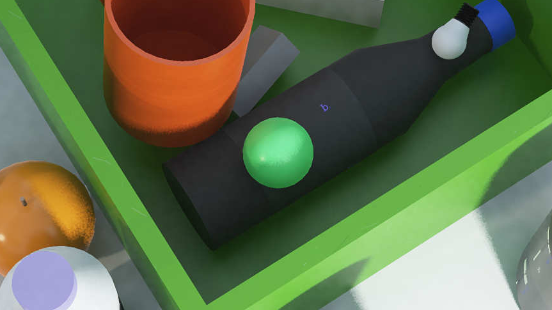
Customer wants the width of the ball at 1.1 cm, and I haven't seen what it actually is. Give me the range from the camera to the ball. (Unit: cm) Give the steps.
Physical size ≈ 3.9 cm
Opposite edges: (243, 153), (313, 153)
Size in pixels = 313 - 243 = 70 px
Focal length ≈ 1310 px
Depth = focal length × physical size / size in pixels = 1310 × 3.9 / 70 = 73.0 cm
